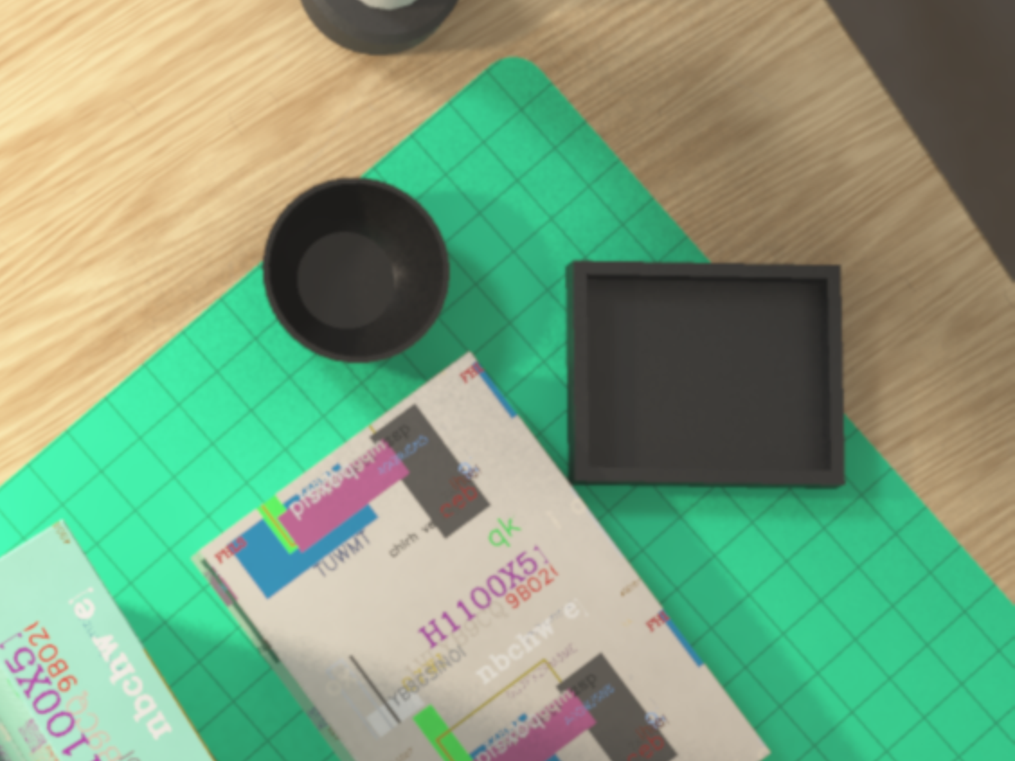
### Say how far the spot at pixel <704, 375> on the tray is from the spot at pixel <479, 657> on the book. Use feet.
0.6 feet.

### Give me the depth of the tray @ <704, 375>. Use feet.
8.1 feet.

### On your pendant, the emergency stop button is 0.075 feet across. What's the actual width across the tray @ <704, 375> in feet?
0.4 feet.

